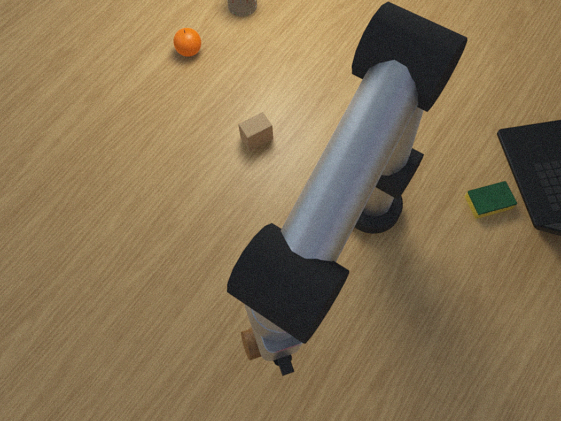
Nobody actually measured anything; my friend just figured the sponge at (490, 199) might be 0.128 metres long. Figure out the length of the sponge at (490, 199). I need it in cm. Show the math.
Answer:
Distance ~ 105.1 cm
Edges: (469, 205), (512, 193)
Apparent size = sqrt((512 - 469)**2 + (205 - 193)**2) = 45 px
Focal length ~ 520 px
Actual size = distance * apparent size / focal length = 105.1 * 45 / 520 = 9.1 cm
